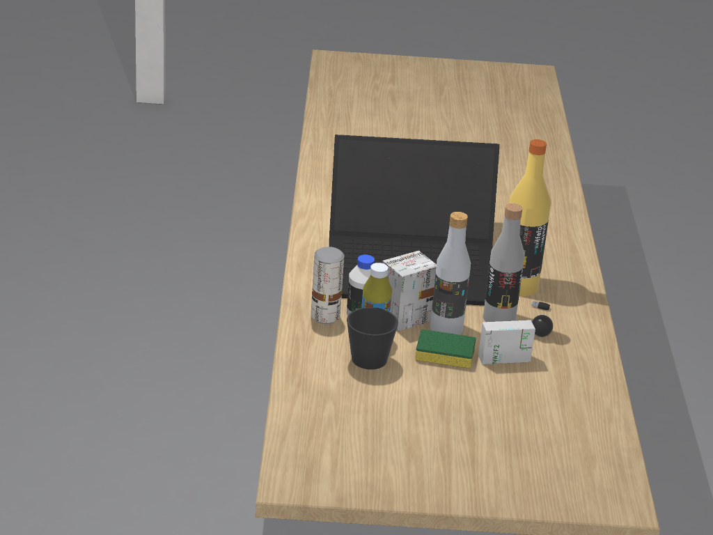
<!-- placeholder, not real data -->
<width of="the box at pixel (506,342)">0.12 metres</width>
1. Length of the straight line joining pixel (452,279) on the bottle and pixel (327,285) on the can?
0.22 metres
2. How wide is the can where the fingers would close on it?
0.05 metres
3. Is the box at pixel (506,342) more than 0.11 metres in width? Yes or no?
no
